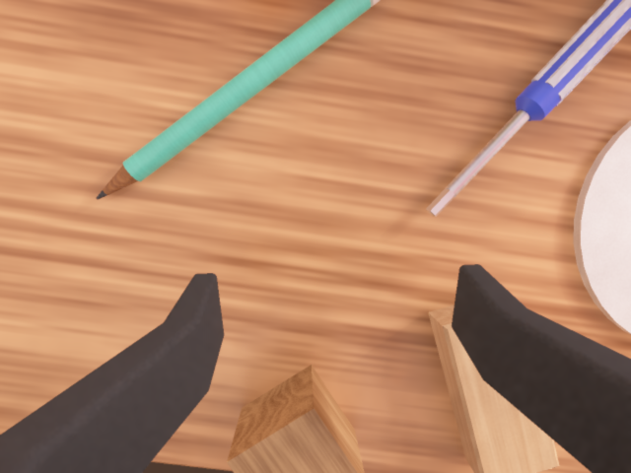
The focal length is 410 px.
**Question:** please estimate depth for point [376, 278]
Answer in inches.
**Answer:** 5.9 inches

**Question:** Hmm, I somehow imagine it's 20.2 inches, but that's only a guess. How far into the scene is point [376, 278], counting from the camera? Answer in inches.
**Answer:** 5.9 inches

